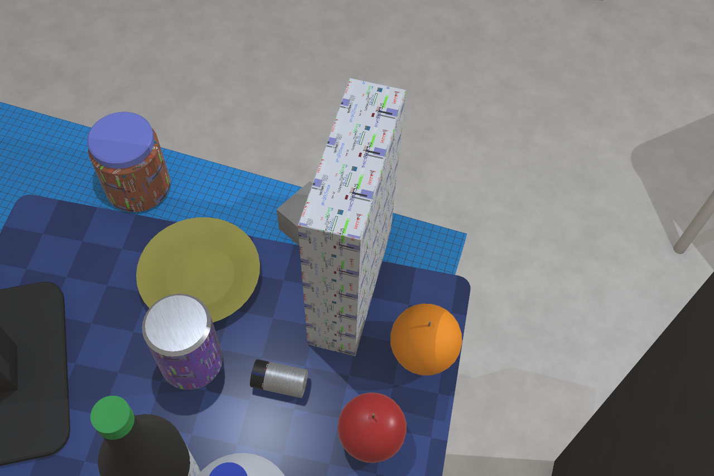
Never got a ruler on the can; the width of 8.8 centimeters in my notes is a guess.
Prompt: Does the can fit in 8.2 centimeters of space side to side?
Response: Yes.

